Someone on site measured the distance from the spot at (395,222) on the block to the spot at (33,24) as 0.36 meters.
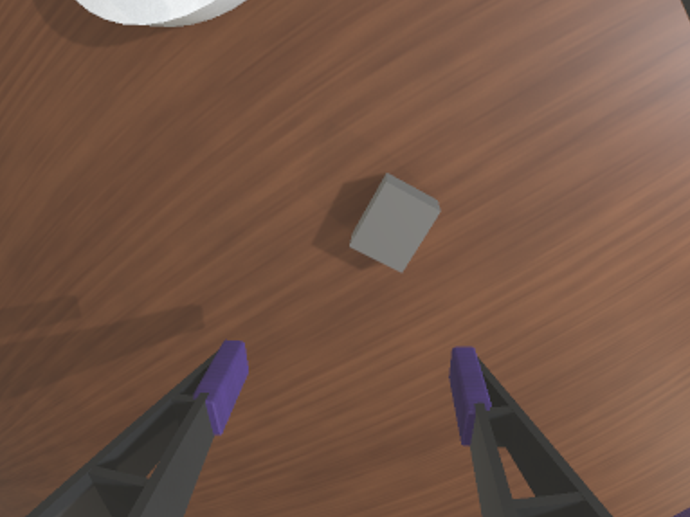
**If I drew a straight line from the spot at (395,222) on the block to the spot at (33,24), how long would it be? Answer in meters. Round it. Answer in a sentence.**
It's 0.36 meters.

